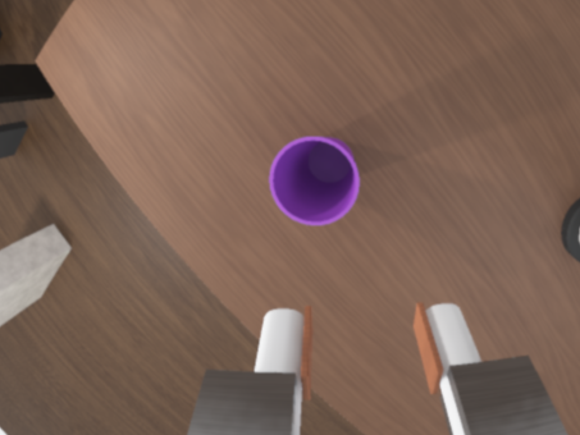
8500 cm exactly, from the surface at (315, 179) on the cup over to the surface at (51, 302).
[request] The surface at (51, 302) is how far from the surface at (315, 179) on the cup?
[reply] Roughly 200.4 cm. The 8500 cm figure must have the wrong number or unit.
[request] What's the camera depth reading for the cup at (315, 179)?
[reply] 42.2 cm
